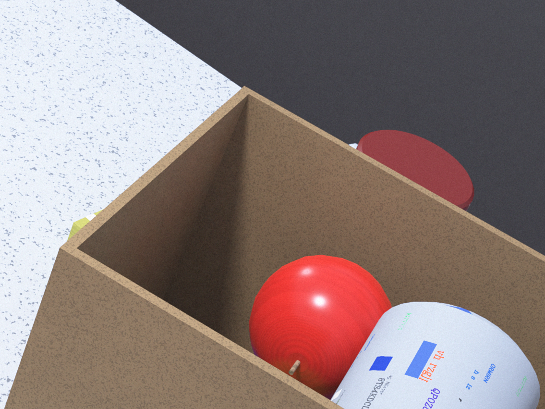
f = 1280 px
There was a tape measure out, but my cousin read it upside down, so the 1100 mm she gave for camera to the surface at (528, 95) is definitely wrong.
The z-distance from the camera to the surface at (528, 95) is 1225 mm.
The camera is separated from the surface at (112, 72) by 1005 mm.
